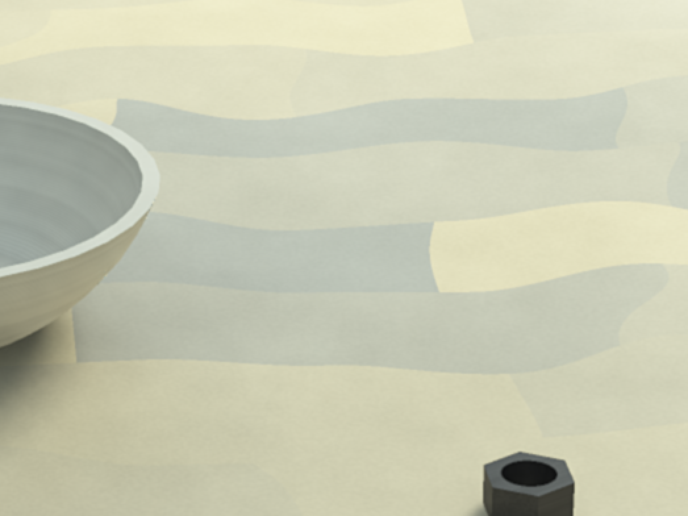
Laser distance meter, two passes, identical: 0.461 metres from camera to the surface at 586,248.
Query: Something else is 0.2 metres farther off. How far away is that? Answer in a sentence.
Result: Going by the figure you gave, it's 0.661 metres.
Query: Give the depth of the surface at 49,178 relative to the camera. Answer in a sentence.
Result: Along the camera's viewing axis, the surface at 49,178 is 0.453 metres out.
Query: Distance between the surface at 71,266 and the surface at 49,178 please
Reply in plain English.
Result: Straight-line distance, the surface at 71,266 to the surface at 49,178: 0.047 metres.
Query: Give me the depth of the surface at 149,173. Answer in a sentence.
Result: The surface at 149,173 is at a depth of 0.434 metres.
